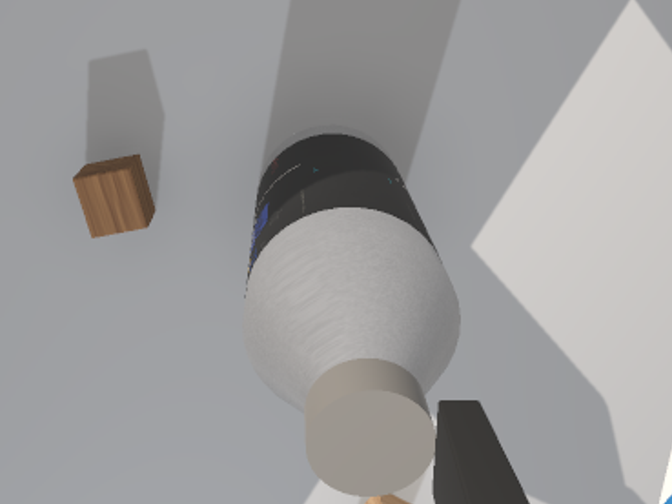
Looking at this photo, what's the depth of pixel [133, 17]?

28.5cm

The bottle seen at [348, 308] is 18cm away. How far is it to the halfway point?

9cm

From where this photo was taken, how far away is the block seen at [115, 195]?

28.5cm

